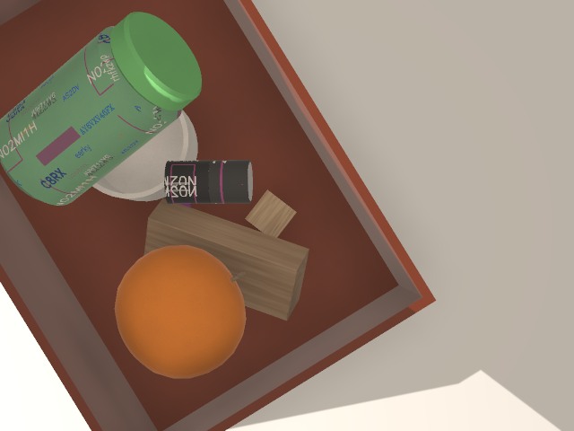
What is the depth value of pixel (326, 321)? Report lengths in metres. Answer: 0.941 m.
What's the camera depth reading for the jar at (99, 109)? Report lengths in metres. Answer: 0.764 m or so.
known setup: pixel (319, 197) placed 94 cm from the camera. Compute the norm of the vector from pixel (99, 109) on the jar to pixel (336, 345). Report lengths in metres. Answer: Straight line: 0.19 m.
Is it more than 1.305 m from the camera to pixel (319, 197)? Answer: No
